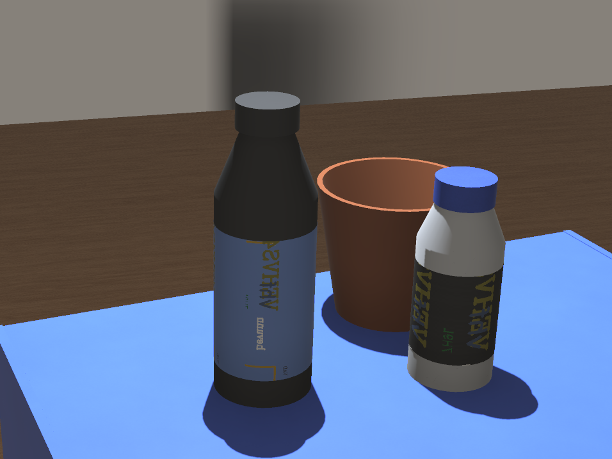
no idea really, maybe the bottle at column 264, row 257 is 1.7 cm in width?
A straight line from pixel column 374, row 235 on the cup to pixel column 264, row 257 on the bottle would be 9.7 cm long.
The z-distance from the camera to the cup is 60.4 cm.
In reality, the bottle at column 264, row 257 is 4.8 cm wide.
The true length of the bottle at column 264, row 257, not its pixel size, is 15.3 cm.
